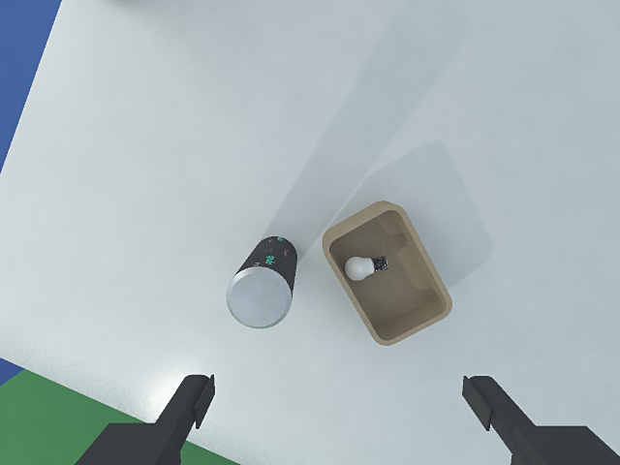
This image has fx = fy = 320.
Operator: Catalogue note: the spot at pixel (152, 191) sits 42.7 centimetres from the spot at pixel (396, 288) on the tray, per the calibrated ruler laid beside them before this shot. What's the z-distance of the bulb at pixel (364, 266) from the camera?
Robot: The camera is 48.7 centimetres from the bulb at pixel (364, 266).
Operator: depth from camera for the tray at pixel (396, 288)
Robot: Depth: 52.9 centimetres.
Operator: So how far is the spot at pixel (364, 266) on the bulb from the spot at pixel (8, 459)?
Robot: I get 87.9 centimetres.
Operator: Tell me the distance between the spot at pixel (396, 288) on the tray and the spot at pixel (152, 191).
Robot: 42.7 centimetres
